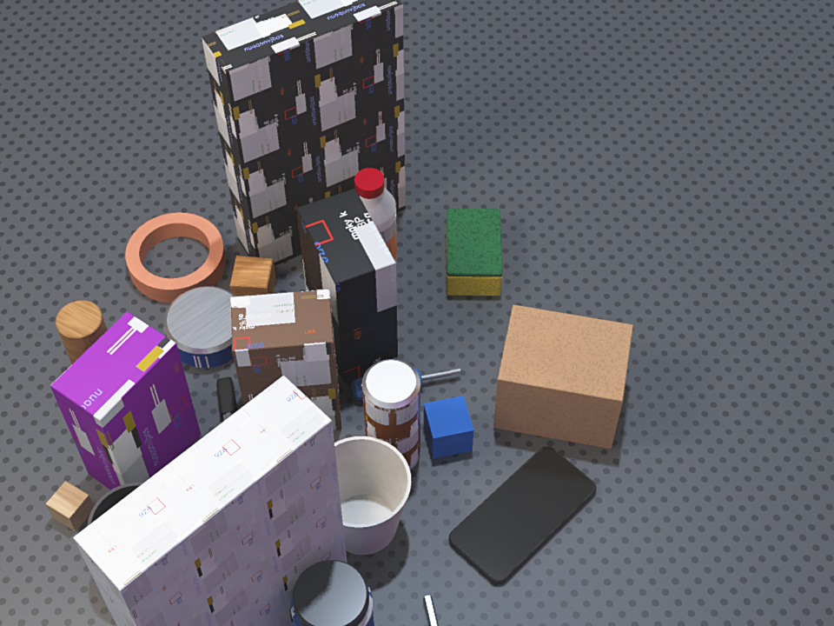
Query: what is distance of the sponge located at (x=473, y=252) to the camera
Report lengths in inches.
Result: 54.6 inches
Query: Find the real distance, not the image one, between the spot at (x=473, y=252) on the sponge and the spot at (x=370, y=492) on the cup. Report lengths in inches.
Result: 11.4 inches
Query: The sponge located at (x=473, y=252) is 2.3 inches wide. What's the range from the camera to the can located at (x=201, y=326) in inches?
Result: 53.1 inches
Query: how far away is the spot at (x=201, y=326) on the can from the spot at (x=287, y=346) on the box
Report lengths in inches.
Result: 7.6 inches
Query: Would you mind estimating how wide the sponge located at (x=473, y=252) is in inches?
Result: 2.3 inches
